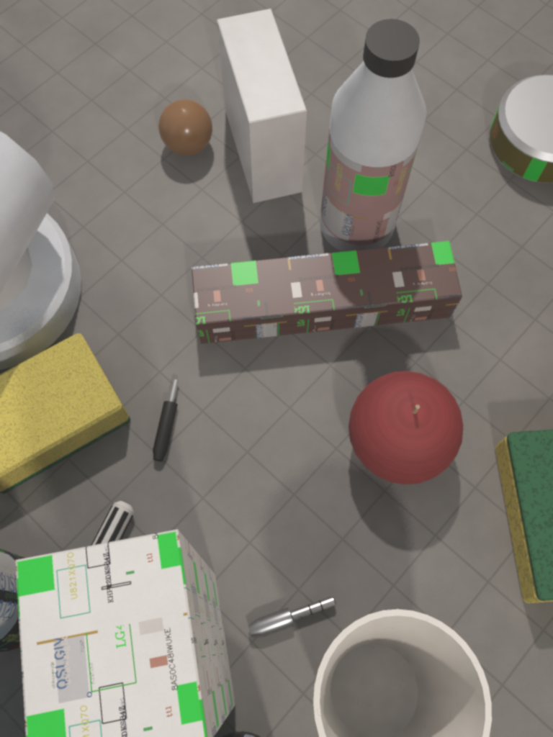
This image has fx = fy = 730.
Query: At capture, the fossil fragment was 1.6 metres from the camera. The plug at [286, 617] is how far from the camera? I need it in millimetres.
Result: ~456mm.
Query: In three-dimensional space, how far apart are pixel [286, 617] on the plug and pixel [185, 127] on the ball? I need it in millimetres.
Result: ~365mm.
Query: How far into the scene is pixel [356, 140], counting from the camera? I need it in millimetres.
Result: ~443mm.
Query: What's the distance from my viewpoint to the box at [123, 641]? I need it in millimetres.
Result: ~276mm.
